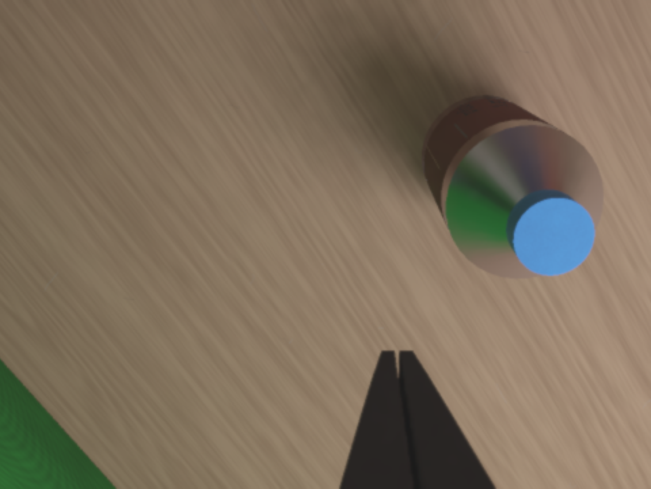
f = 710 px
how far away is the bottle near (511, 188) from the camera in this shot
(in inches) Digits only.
10.8

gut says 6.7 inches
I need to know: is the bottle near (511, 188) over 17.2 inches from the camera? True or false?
false

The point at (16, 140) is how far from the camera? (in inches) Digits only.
15.9

